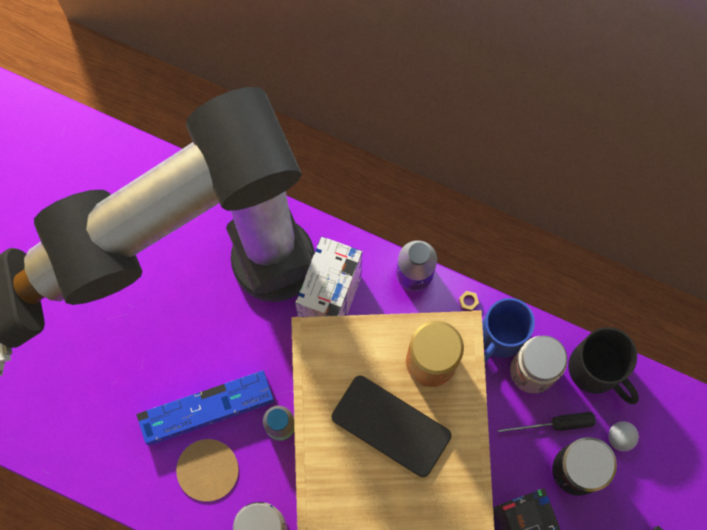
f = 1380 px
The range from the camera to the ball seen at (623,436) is 1.97 m.
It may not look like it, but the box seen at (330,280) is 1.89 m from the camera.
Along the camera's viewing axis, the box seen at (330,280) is 1.89 m out.
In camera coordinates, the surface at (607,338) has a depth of 2 m.
